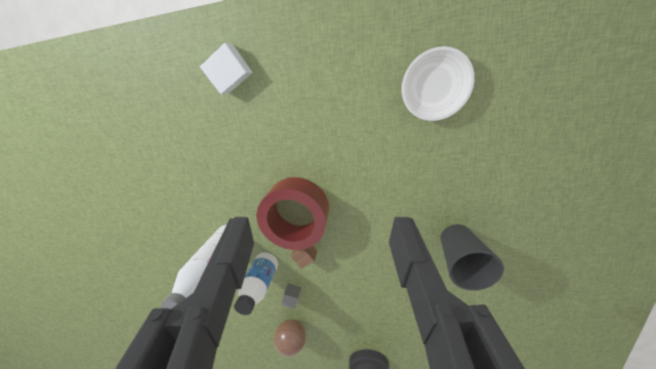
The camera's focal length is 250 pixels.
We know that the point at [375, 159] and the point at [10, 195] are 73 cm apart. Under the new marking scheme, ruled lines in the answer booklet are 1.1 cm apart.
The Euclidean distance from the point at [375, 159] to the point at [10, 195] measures 73 cm.
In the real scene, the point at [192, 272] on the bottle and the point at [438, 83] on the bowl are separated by 43 cm, point to point.
